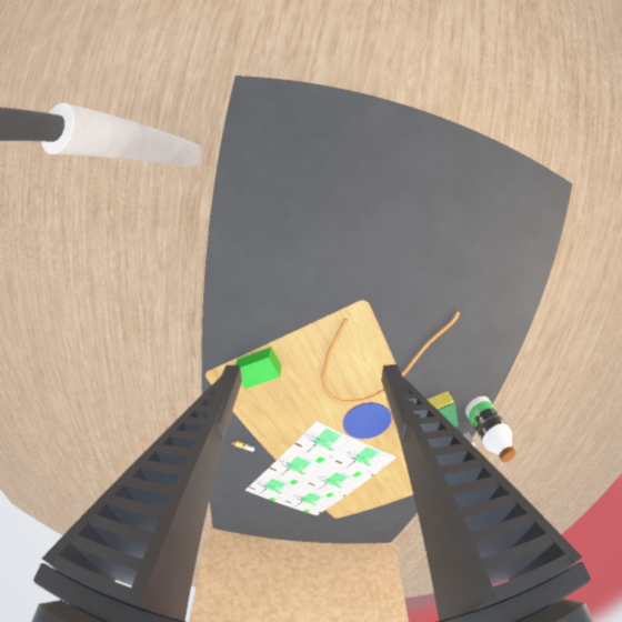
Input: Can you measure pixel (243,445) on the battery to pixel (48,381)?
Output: Somewhere around 165.8 cm.
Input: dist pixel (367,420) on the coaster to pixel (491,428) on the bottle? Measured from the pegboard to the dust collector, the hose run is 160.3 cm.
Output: Estimated: 23.4 cm.
